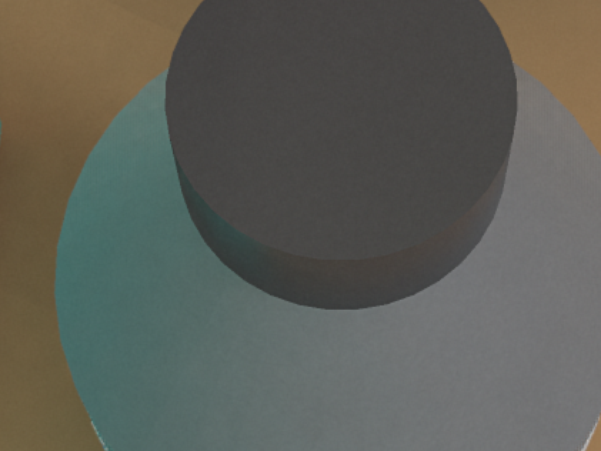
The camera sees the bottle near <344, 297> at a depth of 0.17 m.
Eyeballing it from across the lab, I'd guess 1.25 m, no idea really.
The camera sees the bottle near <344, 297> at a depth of 0.17 m.
